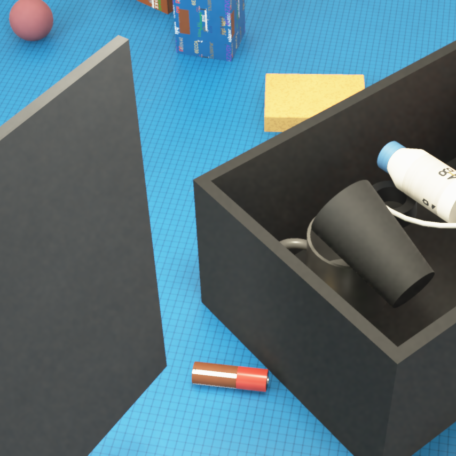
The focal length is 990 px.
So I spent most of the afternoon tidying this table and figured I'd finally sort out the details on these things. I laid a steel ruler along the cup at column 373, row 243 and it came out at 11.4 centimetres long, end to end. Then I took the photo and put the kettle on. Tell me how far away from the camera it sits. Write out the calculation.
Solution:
Actual size: about 11.4 cm (from the question)
Edges: (332, 198), (422, 288)
Size in pixels = sqrt((422 - 332)^2 + (288 - 198)^2) = 127 px
Distance from the camera = focal length * actual size / size in pixels = 990 * 11.4 / 127 = 88.9 cm
